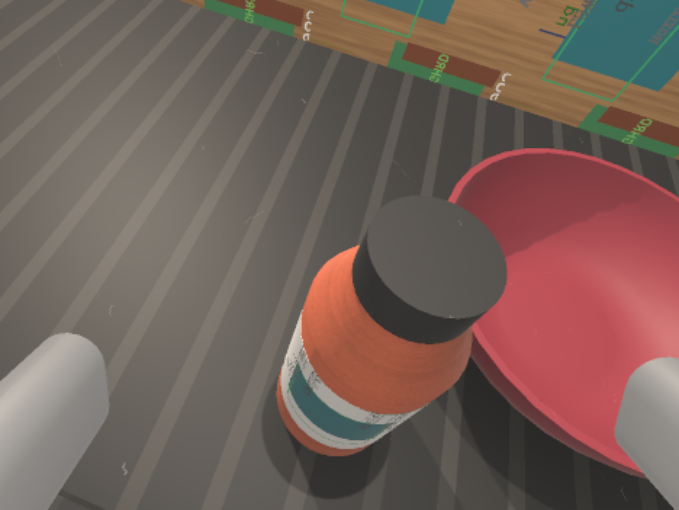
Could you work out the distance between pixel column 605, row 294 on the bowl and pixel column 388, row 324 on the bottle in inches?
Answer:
7.1
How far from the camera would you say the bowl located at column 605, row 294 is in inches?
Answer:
9.2
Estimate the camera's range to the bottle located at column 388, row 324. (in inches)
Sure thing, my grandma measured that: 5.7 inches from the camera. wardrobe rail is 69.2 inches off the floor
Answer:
5.7
